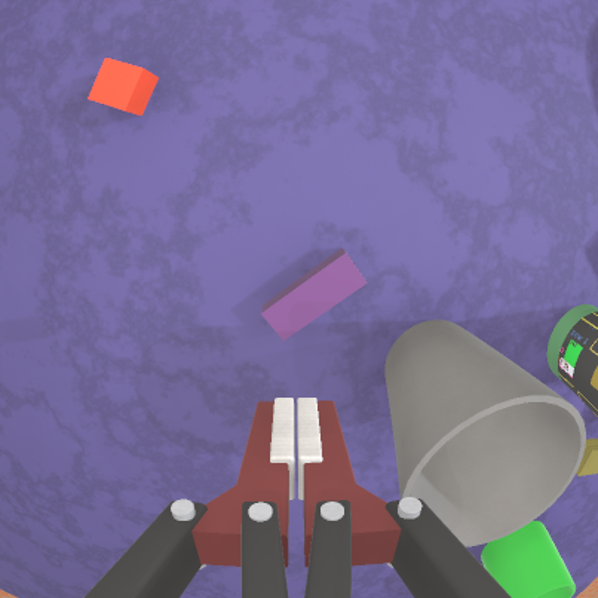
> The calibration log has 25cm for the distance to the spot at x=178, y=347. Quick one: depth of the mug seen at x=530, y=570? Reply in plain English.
The camera is 26.3cm from the mug seen at x=530, y=570.
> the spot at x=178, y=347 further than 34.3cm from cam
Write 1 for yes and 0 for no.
0
